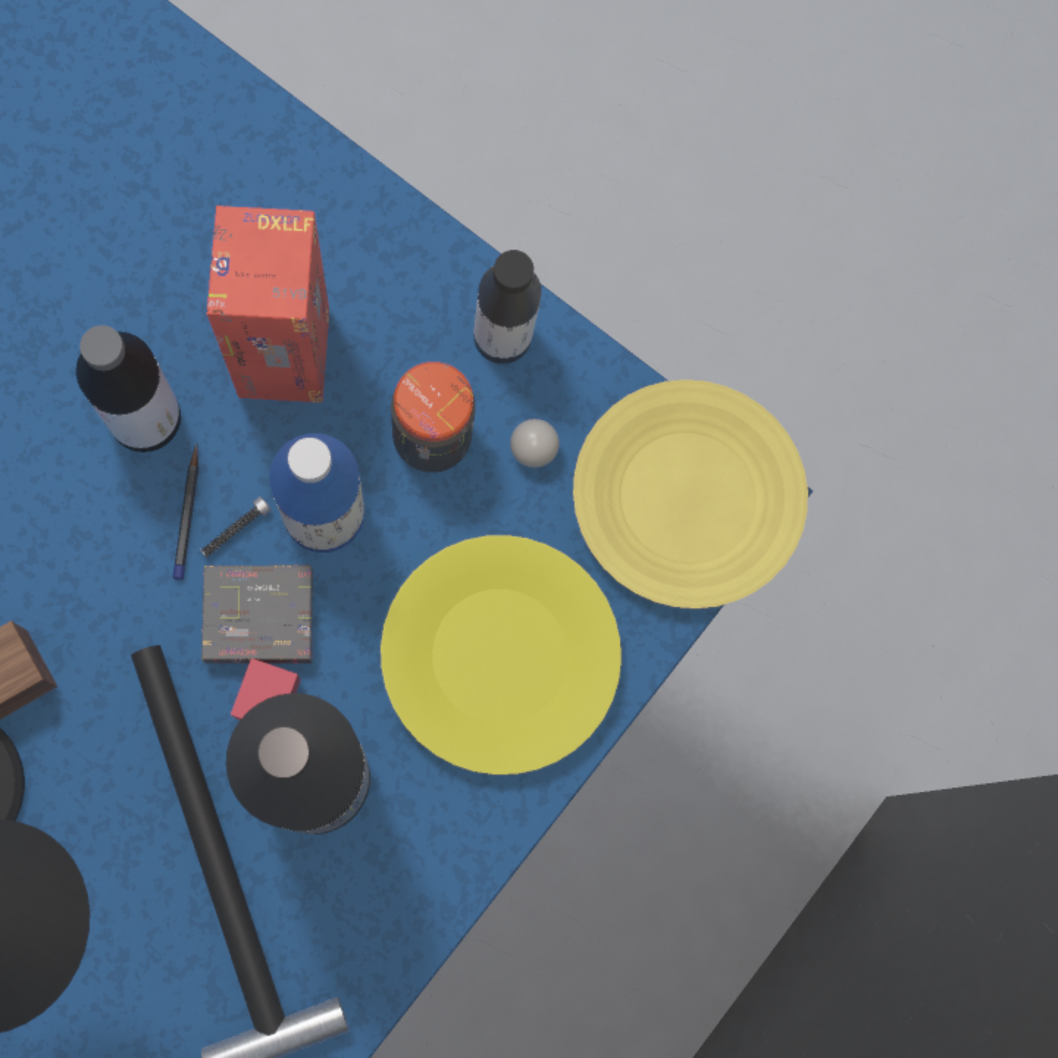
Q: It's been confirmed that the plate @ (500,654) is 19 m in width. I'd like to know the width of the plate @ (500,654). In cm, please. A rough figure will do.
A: About 19 cm, going by the photo. Is 19 m a typo?
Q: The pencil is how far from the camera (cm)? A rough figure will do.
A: 129 cm
